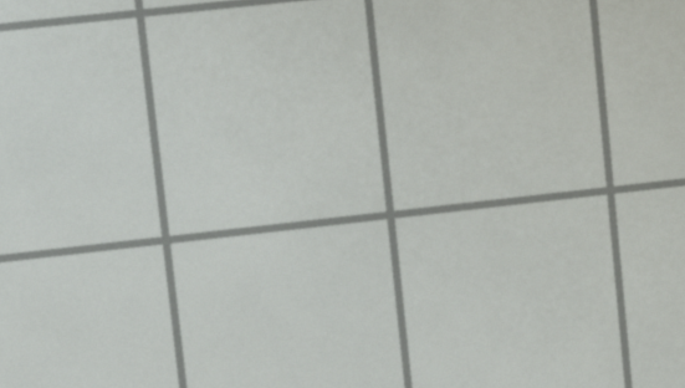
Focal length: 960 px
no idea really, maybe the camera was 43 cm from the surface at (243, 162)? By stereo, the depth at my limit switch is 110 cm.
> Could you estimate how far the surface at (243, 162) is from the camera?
15.3 cm
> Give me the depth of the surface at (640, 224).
15.9 cm
